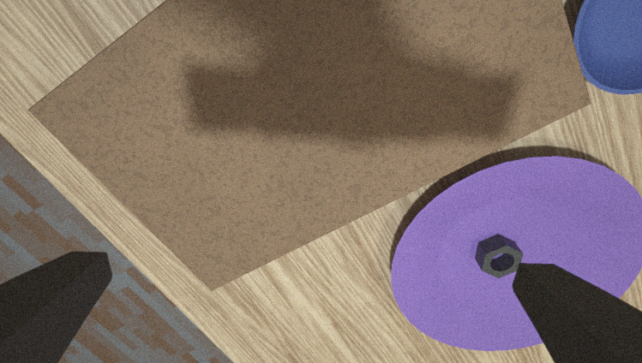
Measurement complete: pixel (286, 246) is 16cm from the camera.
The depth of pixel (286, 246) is 16cm.
